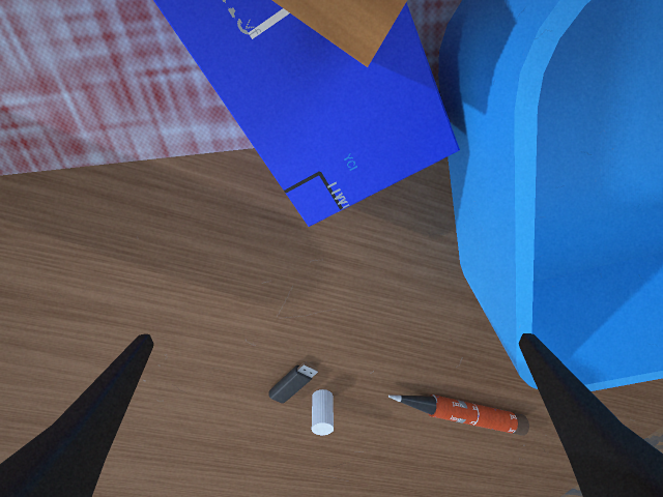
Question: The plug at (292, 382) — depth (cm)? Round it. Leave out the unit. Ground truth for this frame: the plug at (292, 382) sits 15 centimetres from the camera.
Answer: 15

